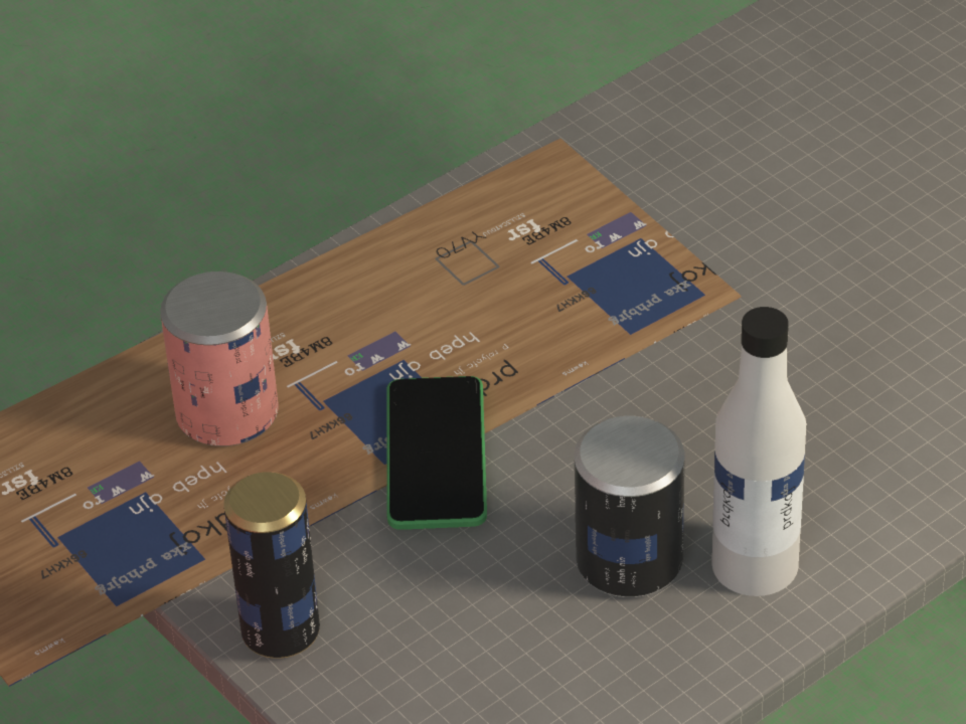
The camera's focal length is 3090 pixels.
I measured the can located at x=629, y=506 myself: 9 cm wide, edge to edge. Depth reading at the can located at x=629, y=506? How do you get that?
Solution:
True span = 9.0 cm, as given
Edge pixels: (575, 506), (683, 506)
Apparent span = 683 − 575 = 108 px
Depth = focal length × true span ÷ apparent span = 3090 × 9.0 ÷ 108 = 257.5 cm
